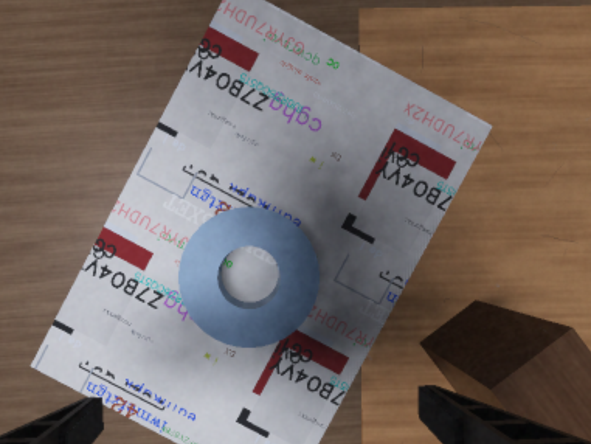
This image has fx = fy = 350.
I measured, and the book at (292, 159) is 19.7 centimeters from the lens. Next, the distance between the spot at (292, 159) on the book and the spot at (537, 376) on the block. 14.9 centimeters.
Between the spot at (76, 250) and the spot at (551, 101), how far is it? 29.4 centimeters.
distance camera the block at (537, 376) 15.1 centimeters.
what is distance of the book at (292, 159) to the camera 19.7 centimeters.
